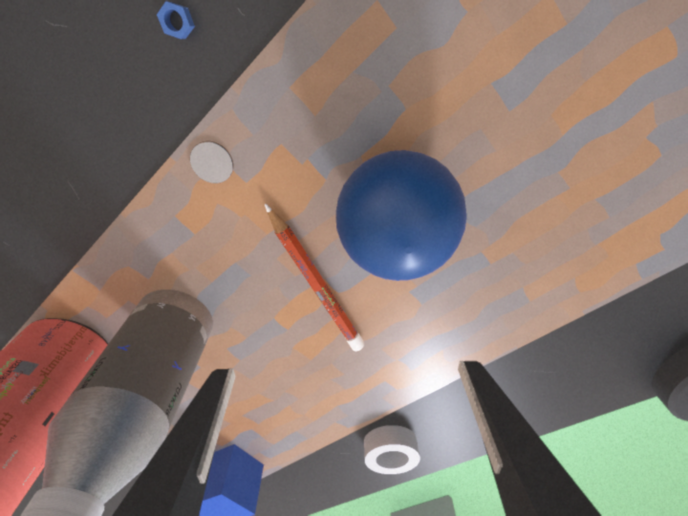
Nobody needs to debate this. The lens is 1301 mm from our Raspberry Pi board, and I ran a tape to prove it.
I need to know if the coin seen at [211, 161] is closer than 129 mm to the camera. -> No.
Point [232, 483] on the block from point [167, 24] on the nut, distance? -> Around 365 mm, point to point.
